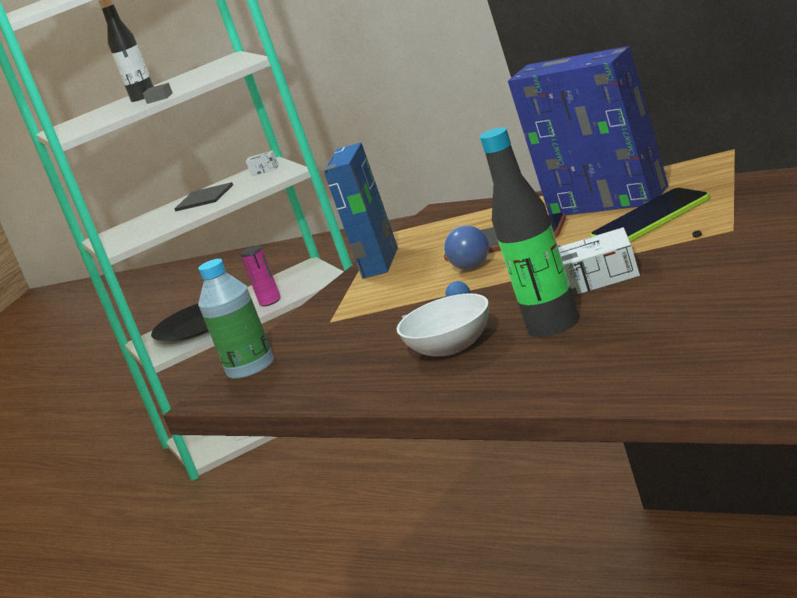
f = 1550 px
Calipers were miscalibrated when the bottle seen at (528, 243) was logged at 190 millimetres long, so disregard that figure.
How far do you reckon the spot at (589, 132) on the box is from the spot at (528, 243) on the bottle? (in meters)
0.36 m
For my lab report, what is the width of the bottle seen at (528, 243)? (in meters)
0.06 m
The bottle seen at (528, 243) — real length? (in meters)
0.24 m
